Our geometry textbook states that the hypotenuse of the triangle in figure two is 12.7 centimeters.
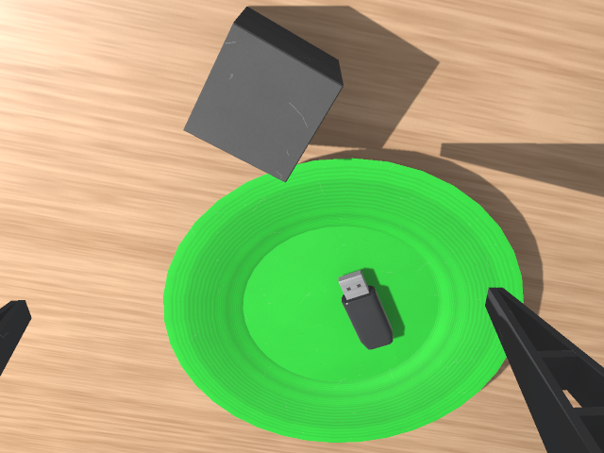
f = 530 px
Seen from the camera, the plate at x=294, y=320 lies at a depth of 28.2 centimeters.
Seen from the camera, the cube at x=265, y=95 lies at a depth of 18.4 centimeters.
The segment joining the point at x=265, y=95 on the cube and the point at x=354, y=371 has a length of 17.7 centimeters.
